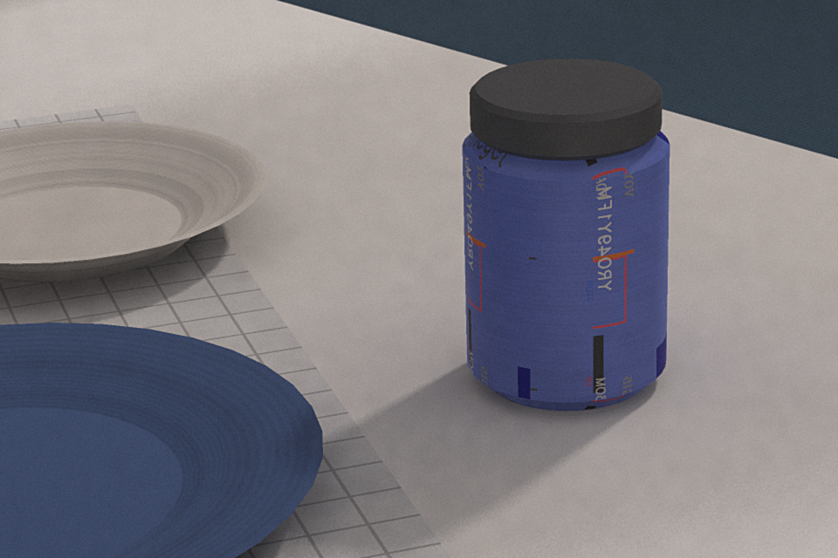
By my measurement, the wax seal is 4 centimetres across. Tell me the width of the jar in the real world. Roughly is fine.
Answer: 7 centimetres.
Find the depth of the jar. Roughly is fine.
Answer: 71 centimetres.
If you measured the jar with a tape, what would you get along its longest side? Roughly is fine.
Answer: 12 centimetres.
